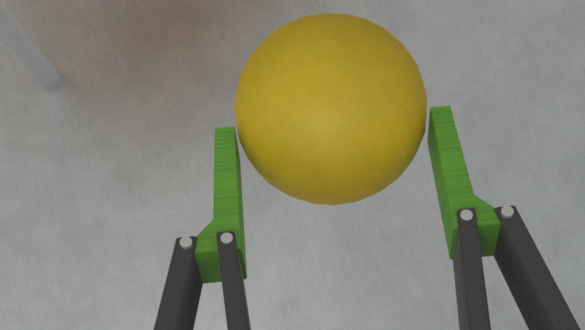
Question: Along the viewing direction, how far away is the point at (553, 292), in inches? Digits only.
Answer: 14.3

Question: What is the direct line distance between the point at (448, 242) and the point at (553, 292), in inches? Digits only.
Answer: 1.9

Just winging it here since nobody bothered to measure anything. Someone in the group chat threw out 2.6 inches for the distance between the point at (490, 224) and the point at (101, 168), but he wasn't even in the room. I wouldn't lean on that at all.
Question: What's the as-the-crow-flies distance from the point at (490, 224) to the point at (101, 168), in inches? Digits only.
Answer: 39.3

